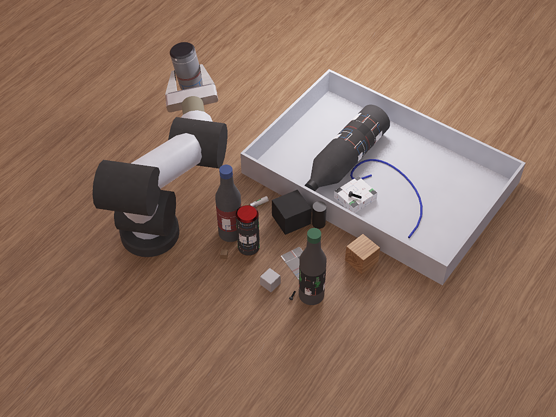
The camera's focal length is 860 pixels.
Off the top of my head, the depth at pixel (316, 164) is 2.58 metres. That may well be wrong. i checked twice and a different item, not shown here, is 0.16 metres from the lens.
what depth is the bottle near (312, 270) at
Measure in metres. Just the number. 1.88
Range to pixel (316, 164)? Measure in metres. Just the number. 2.17
